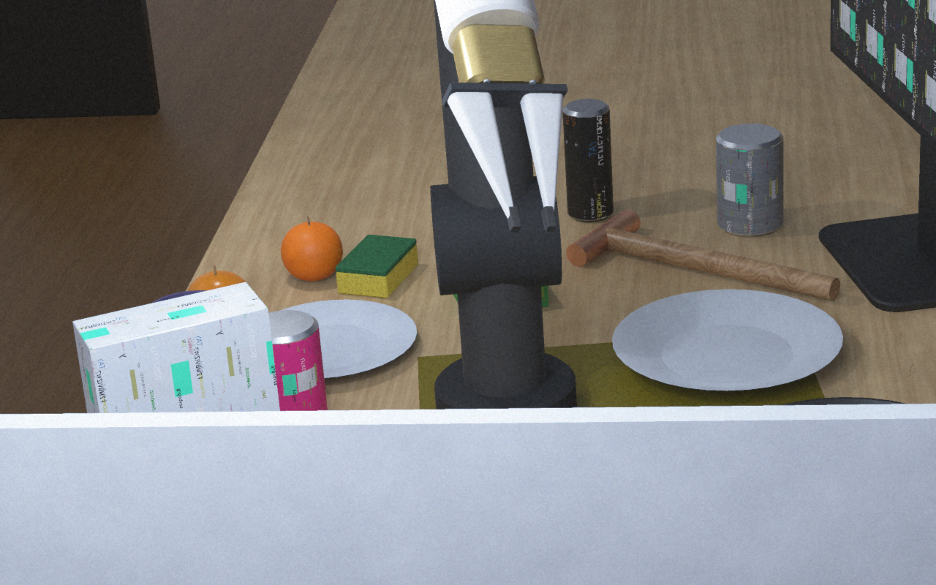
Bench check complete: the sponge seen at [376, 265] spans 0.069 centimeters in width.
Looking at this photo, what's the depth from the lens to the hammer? Roughly 221 centimeters.
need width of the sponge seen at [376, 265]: 0.069 centimeters can't be right. It looks like about 8 centimeters.
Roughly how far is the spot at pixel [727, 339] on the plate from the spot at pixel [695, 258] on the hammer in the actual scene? Roughly 17 centimeters.
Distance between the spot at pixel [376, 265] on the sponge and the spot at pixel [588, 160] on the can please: Roughly 29 centimeters.
